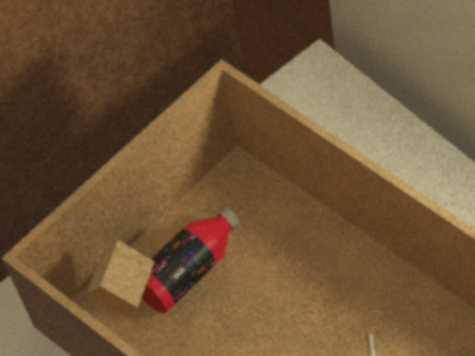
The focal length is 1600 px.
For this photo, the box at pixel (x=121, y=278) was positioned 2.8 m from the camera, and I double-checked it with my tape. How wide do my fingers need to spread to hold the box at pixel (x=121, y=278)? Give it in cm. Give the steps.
Distance ≈ 280.0 cm (from the question)
Edges: (96, 268), (143, 287)
Apparent size = sqrt((143 - 96)^2 + (287 - 268)^2) = 51 px
Real size = distance * apparent size / focal length = 280.0 * 51 / 1600 = 8.9 cm
